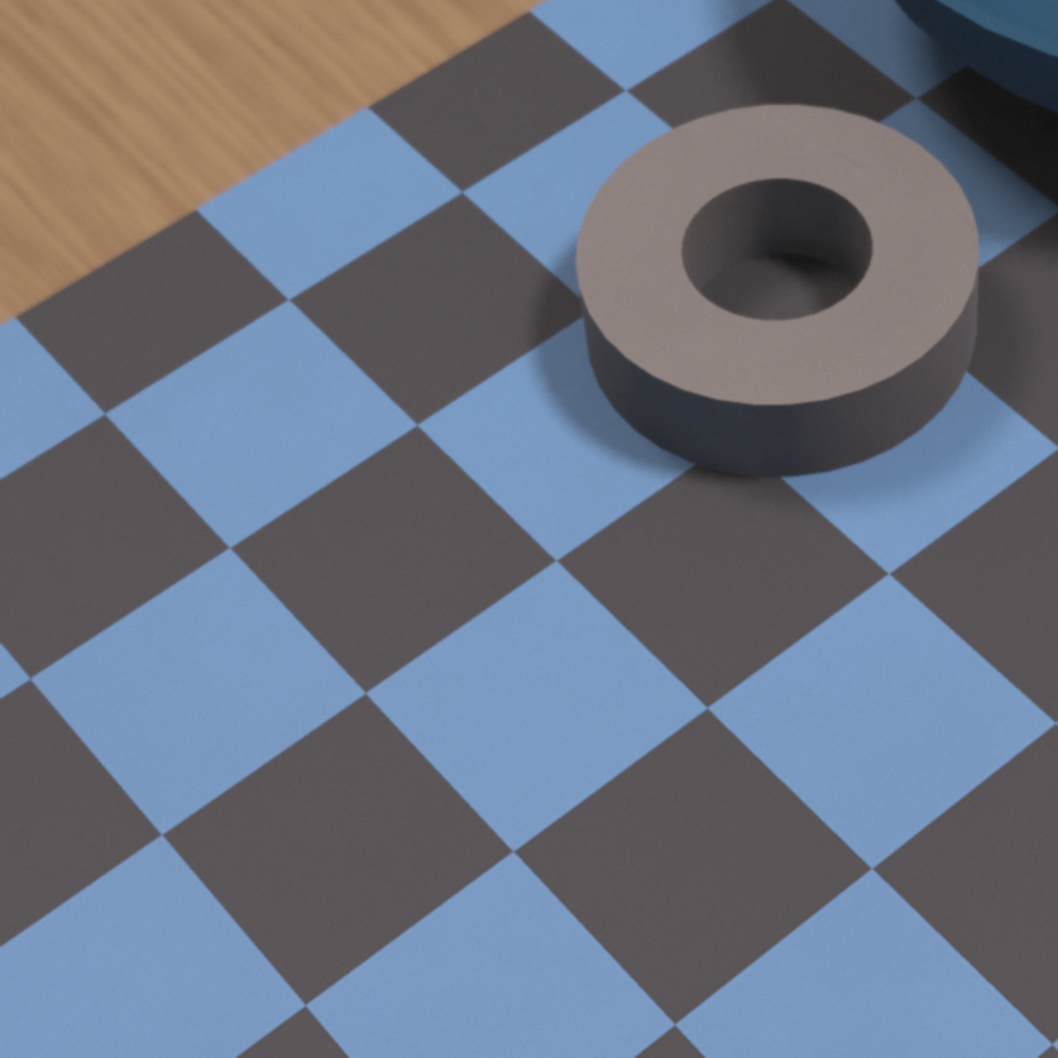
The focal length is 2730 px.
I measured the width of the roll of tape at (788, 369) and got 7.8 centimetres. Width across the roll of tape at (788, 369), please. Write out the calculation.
Physical size = 7.8 cm (your figure)
There's nothing to calculate: the width is 7.8 cm.
